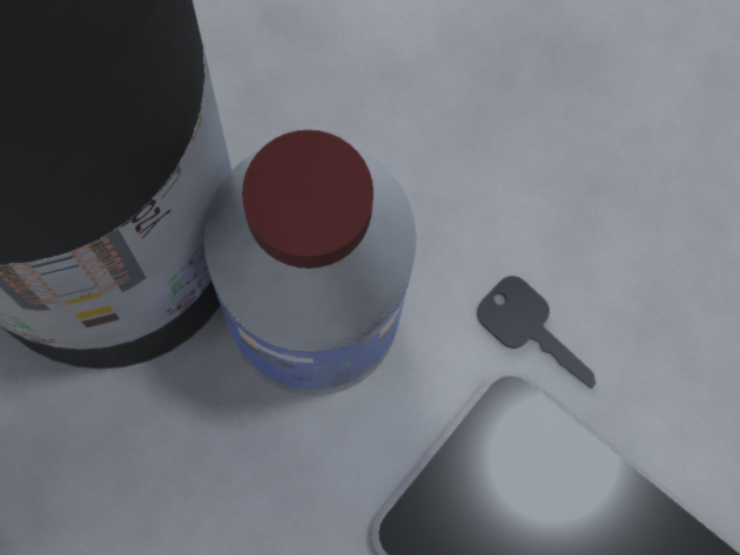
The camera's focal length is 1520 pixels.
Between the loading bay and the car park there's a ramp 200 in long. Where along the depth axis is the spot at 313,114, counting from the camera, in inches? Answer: 19.9
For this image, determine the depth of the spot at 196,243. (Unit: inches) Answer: 15.9
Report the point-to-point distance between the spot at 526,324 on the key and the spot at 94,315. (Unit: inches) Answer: 6
